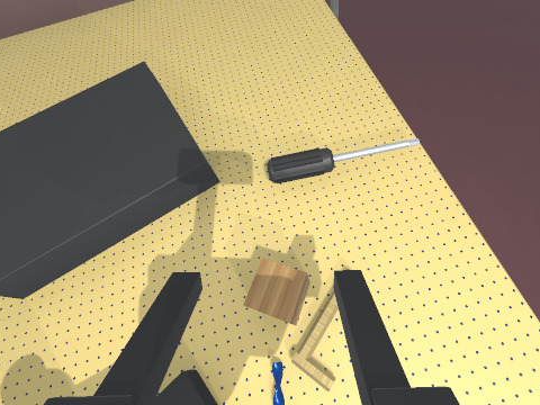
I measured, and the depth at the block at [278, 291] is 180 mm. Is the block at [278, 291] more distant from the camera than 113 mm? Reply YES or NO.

YES.

